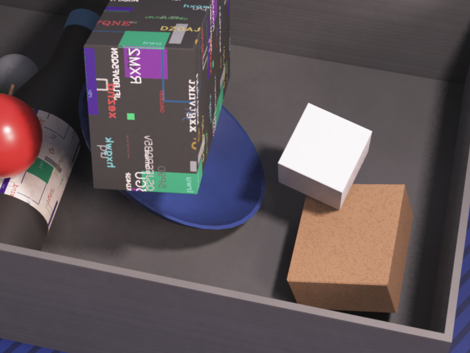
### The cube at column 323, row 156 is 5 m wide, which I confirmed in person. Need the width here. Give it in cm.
Roughly 5 centimeters. The 5 m figure must have the wrong number or unit.

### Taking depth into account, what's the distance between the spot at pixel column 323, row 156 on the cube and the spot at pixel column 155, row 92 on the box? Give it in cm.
14 centimeters

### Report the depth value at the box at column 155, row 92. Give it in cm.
68.4 centimeters

